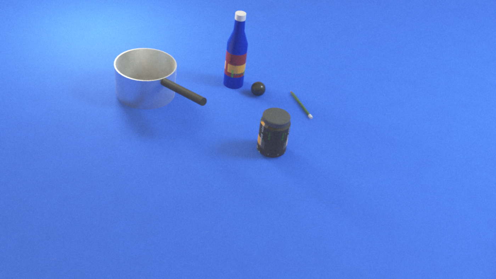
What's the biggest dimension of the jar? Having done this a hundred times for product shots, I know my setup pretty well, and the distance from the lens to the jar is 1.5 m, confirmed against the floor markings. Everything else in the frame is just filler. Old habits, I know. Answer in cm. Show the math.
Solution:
Distance from the camera ≈ 150.0 cm, as given
Endpoints: (270, 157), (277, 107)
Size in pixels = √((277 - 270)² + (157 - 107)²) = 50 px
Focal length ≈ 590 px
Real size = distance from the camera × size in pixels / focal length = 150.0 × 50 / 590 = 12.7 cm
